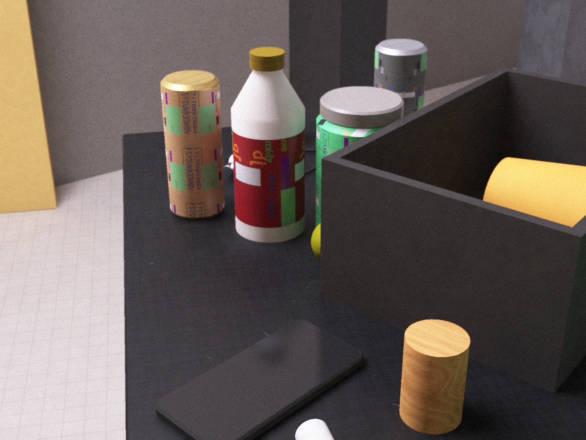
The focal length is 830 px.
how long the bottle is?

174 mm

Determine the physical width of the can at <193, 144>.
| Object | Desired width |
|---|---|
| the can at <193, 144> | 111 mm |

52 mm

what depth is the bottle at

718 mm

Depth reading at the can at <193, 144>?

759 mm

